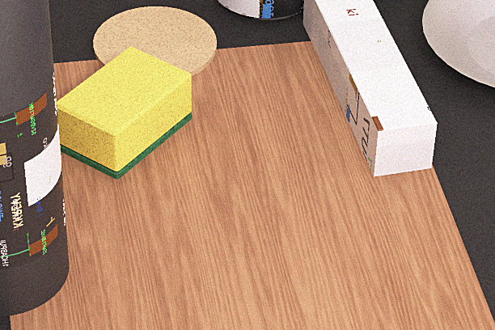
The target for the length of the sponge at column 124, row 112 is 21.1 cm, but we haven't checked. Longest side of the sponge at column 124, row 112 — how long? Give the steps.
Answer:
Depth: about 113.3 cm
Endpoints: (68, 156), (176, 67)
Apparent size = sqrt((176 - 68)^2 + (156 - 67)^2) = 140 px
Focal length: about 1640 px
True size = depth * apparent size / focal length = 113.3 * 140 / 1640 = 9.7 cm
